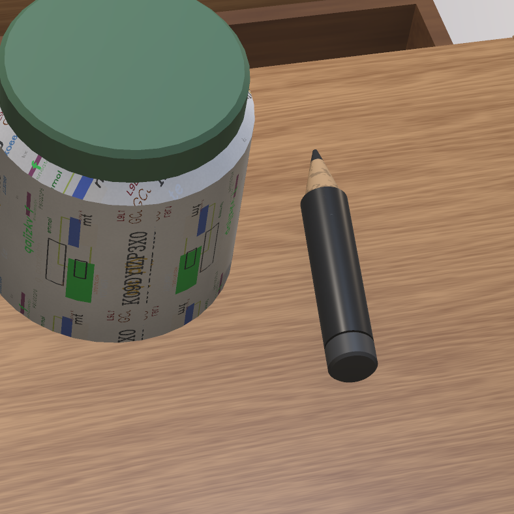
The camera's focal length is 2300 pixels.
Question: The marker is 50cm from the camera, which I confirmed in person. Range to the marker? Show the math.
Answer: Distance ≈ 50.0 cm (given)
No estimate is needed, so the answer is 50.0 cm.
